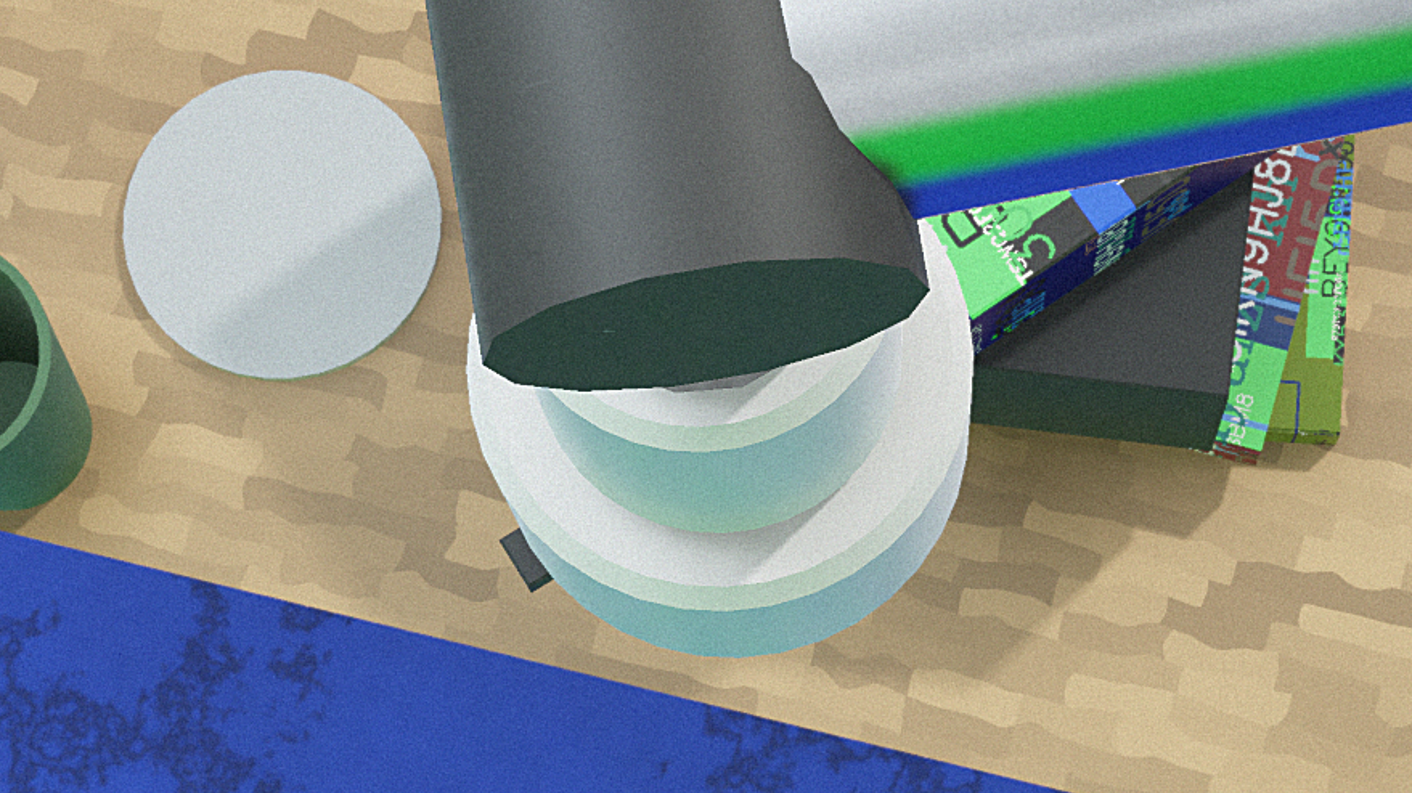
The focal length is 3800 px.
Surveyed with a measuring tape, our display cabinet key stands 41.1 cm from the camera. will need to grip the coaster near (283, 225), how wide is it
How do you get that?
Distance from the camera ≈ 109.2 cm
Endpoints: (124, 225), (440, 225)
Span in the image = 440 − 124 = 316 px
Actual span = distance from the camera × span in the image ÷ focal length = 109.2 × 316 ÷ 3800 = 9.1 cm
